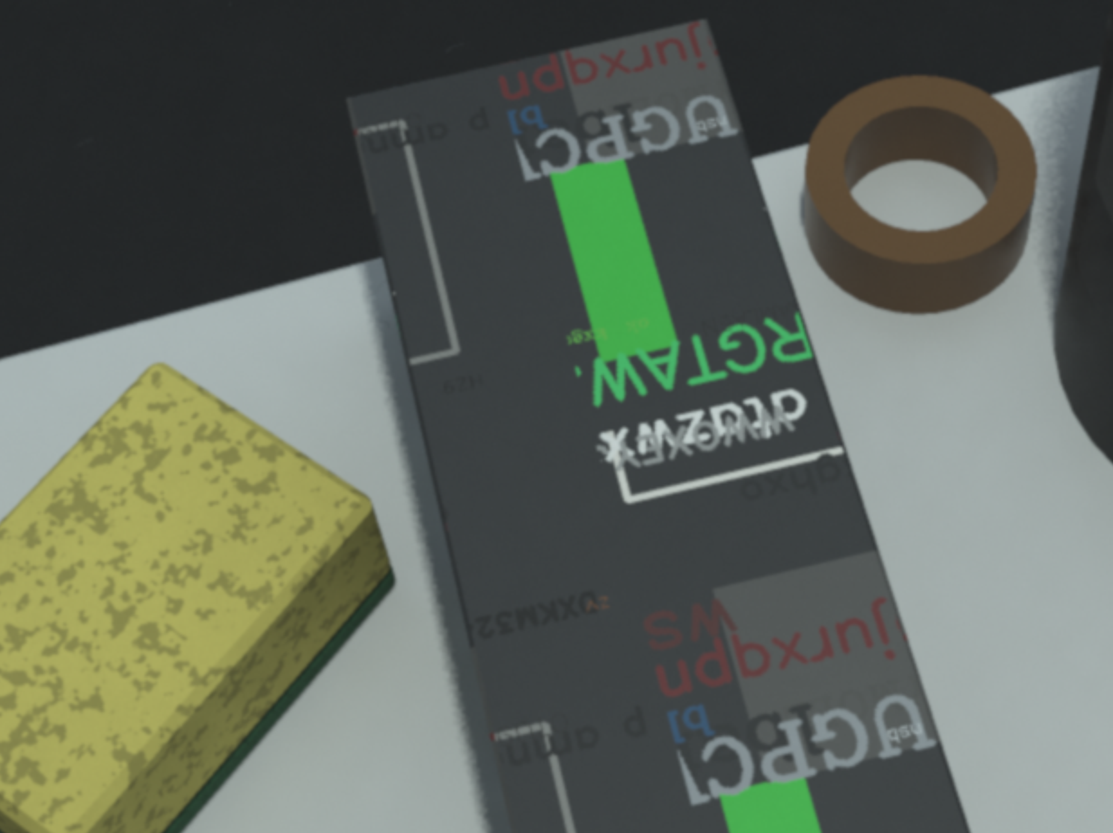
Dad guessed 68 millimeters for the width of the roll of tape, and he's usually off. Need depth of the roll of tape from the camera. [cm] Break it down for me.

Real size ≈ 4.7 cm
Endpoints: (805, 194), (1034, 194)
Size in pixels = 1034 - 805 = 229 px
Focal length ≈ 2400 px
Distance = focal length * real size / size in pixels = 2400 * 4.7 / 229 = 49.3 cm
